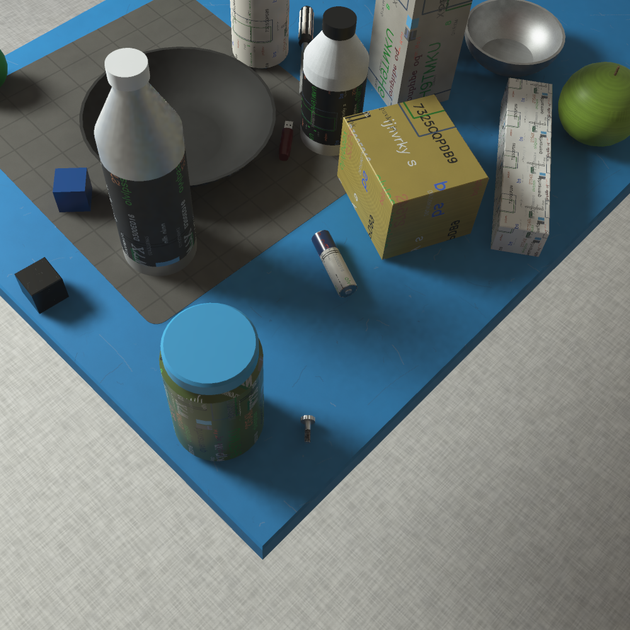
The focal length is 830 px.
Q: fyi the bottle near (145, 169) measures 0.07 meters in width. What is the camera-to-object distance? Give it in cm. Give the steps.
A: True size = 7.0 cm, as given
Edges: (103, 171), (185, 151)
Size in pixels = sqrt((185 - 103)^2 + (171 - 151)^2) = 84 px
Depth = focal length * true size / size in pixels = 830 * 7.0 / 84 = 69.2 cm
